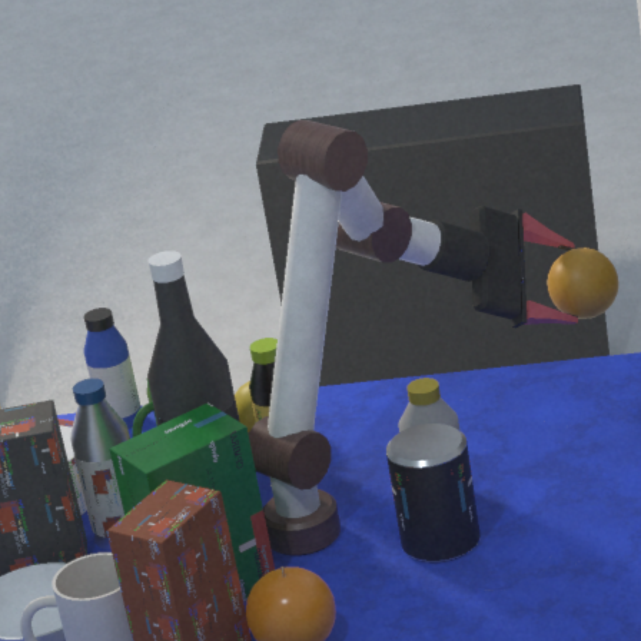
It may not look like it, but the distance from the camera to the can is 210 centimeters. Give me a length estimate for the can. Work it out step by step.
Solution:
Depth = 210.0 cm (as stated)
Opposite edges: (422, 425), (445, 561)
Size in pixels = √((445 - 422)² + (561 - 425)²) = 138 px
Focal length ≈ 2310 px
Physical size = depth × size in pixels / focal length = 210.0 × 138 / 2310 = 12.5 cm
